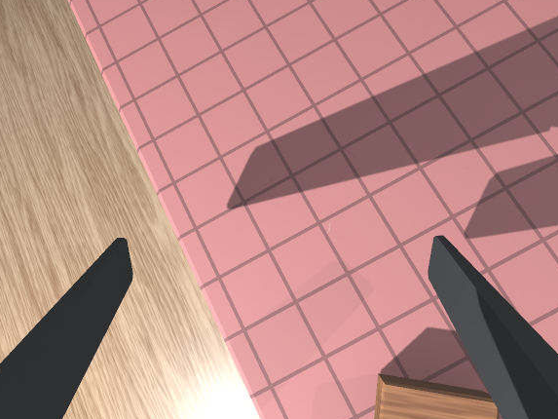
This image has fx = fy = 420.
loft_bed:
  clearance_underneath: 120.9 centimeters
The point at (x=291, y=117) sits 17 centimeters from the camera.
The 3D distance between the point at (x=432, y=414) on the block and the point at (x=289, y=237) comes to 7.4 centimeters.
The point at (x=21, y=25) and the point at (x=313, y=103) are 112.9 centimeters apart.
